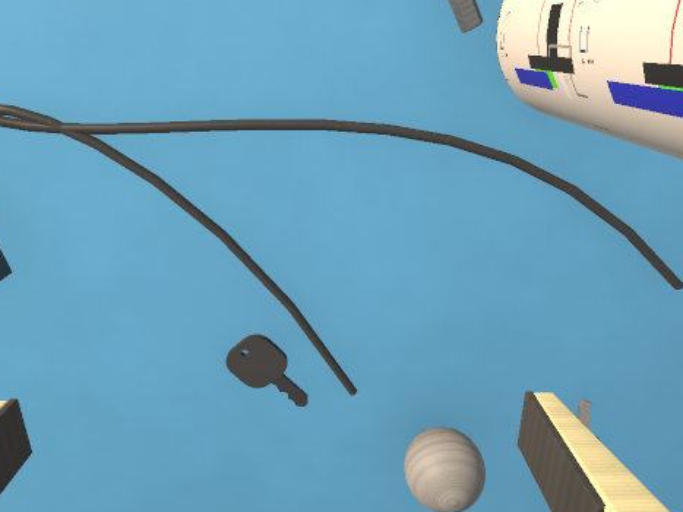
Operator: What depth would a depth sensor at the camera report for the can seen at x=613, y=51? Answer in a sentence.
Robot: The depth of the can seen at x=613, y=51 is 0.108 meters.
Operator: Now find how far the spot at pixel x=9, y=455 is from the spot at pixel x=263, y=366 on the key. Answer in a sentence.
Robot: The distance from the spot at pixel x=263, y=366 on the key to the spot at pixel x=9, y=455 is 0.16 meters.
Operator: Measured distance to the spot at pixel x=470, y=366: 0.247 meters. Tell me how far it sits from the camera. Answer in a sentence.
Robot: The camera sees the spot at pixel x=470, y=366 at a depth of 0.247 meters.
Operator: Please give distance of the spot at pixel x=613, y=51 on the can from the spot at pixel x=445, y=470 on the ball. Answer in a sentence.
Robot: The direct distance between the spot at pixel x=613, y=51 on the can and the spot at pixel x=445, y=470 on the ball works out to 0.19 meters.
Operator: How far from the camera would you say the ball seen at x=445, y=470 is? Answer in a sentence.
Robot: Seen from the camera, the ball seen at x=445, y=470 lies at a depth of 0.229 meters.
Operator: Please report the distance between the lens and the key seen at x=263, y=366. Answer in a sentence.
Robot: The key seen at x=263, y=366 is at a depth of 0.241 meters.
